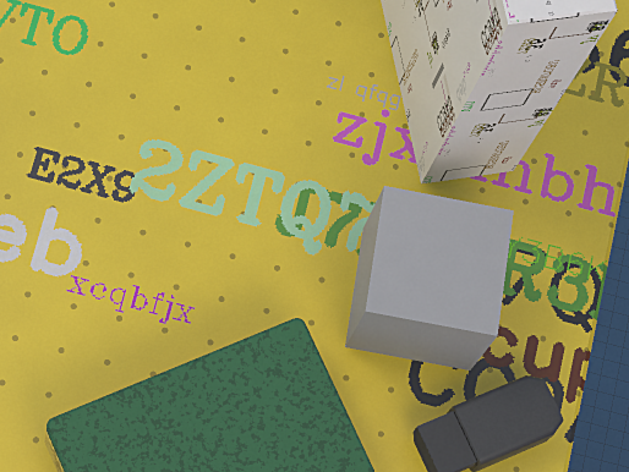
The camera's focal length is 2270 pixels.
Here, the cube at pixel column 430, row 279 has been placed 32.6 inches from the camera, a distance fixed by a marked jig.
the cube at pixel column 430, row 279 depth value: 32.6 inches
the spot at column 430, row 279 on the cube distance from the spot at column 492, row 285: 0.9 inches
